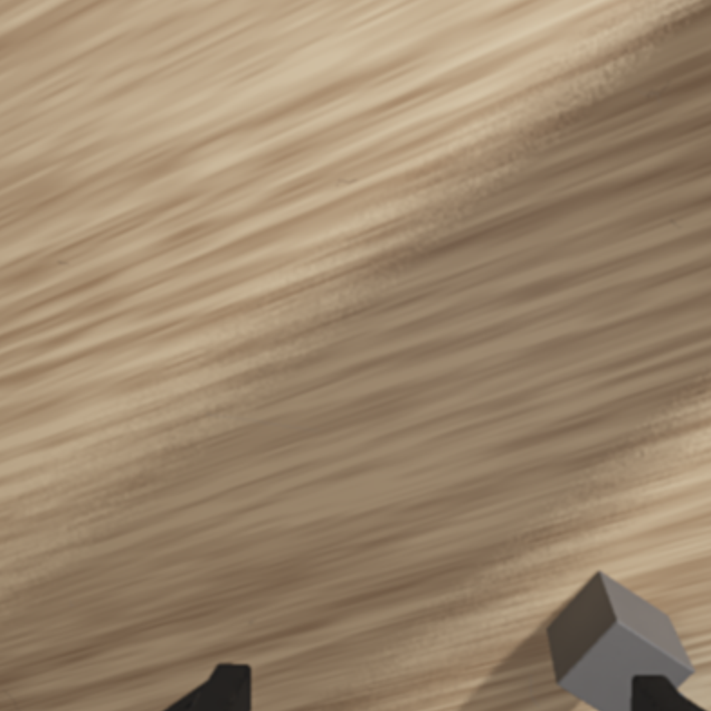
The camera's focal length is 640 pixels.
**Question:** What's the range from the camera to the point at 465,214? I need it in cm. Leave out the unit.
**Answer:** 24.2

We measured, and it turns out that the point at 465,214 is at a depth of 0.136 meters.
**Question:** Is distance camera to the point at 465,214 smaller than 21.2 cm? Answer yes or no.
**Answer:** Yes.

